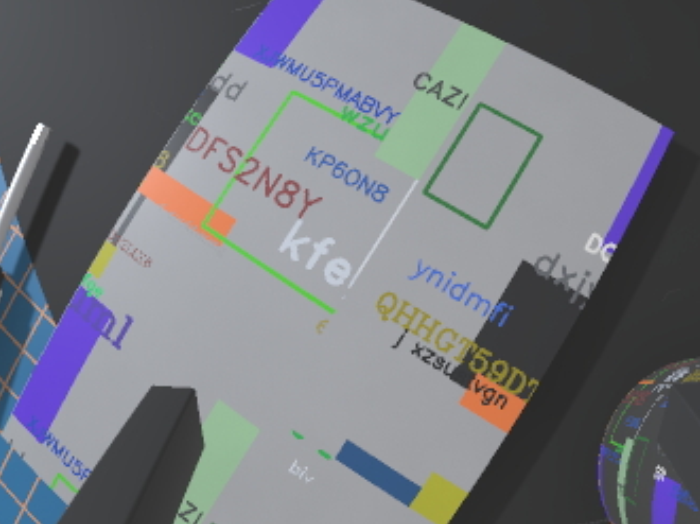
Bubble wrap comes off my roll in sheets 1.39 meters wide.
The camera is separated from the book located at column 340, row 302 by 0.21 meters.
